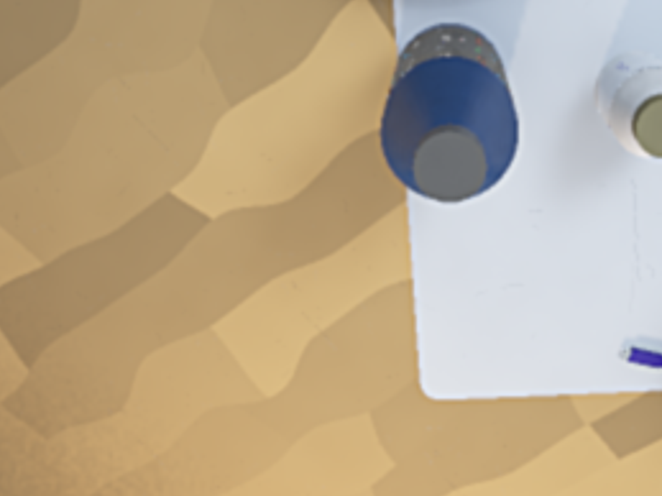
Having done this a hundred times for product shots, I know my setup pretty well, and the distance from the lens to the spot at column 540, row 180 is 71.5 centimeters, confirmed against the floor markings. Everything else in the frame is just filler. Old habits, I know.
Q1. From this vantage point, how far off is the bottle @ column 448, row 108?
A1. 50.9 centimeters

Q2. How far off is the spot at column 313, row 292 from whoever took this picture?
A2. 77 centimeters

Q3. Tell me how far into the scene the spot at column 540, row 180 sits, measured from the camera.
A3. 71.5 centimeters

